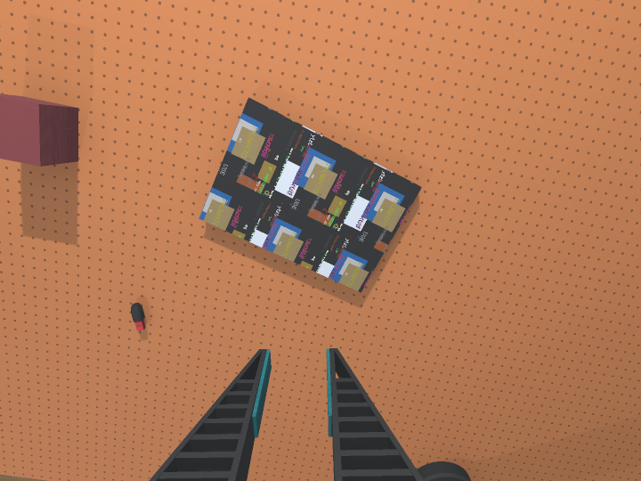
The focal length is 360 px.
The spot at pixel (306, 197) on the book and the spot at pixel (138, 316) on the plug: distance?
232 mm.

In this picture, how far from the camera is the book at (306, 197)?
360 mm.

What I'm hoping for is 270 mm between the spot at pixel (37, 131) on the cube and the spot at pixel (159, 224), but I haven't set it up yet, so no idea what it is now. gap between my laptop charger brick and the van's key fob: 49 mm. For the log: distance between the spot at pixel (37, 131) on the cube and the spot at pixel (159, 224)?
128 mm.

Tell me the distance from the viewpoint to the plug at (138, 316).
400 mm.

